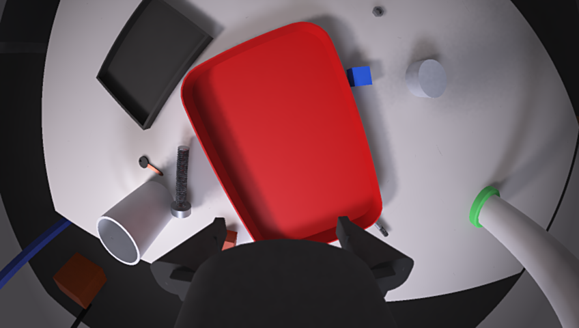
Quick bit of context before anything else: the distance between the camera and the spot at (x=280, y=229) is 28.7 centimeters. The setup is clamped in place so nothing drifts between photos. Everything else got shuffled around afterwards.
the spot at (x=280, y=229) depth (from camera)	28.7 centimeters
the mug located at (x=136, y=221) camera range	18.9 centimeters
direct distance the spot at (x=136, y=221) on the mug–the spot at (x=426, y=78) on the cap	37.3 centimeters
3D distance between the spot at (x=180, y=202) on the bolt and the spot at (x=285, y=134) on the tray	16.3 centimeters
